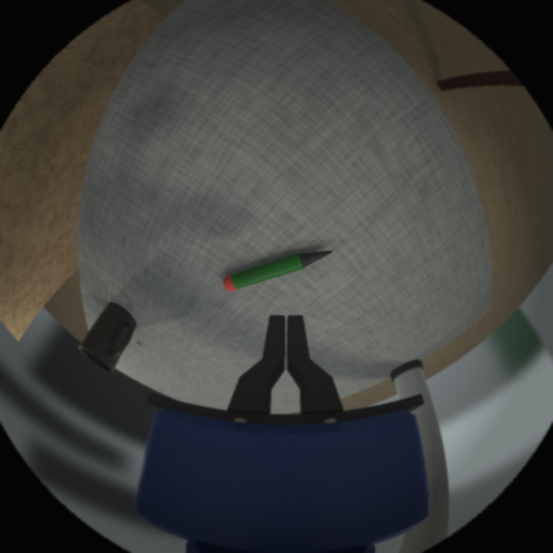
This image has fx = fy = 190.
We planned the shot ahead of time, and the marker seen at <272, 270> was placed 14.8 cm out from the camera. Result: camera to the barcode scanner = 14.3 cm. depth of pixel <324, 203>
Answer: 12.7 cm
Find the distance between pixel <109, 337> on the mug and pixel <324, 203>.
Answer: 27.9 cm
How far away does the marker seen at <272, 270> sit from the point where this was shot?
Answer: 14.8 cm
